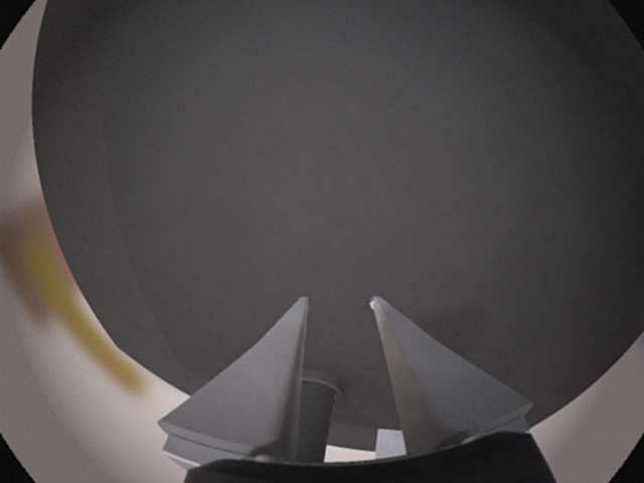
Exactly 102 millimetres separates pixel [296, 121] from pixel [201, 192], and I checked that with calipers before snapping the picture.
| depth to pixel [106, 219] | 1067 millimetres |
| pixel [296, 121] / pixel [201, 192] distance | 102 millimetres |
